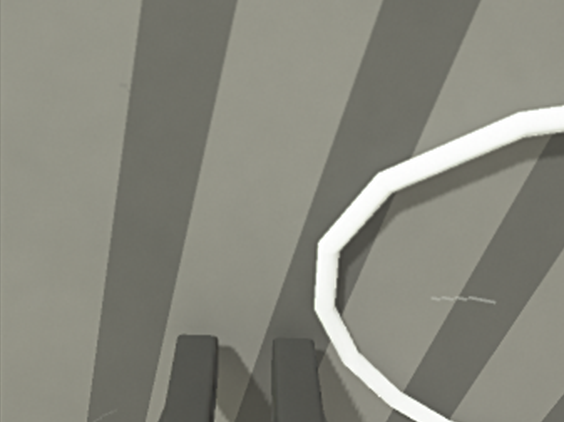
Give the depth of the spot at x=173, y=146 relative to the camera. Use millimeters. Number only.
90
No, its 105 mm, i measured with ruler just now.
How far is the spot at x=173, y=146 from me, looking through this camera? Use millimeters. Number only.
105
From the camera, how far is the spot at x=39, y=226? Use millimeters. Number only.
114
